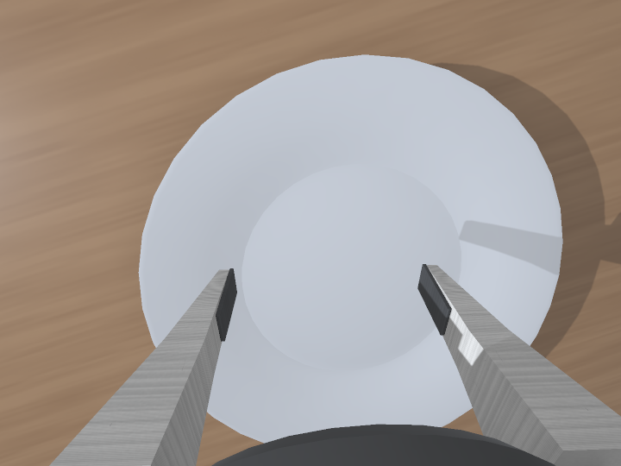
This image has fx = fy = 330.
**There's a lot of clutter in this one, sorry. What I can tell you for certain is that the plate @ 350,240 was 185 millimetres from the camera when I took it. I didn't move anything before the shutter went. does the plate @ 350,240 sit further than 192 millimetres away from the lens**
No.

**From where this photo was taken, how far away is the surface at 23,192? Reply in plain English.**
The camera is 164 millimetres from the surface at 23,192.

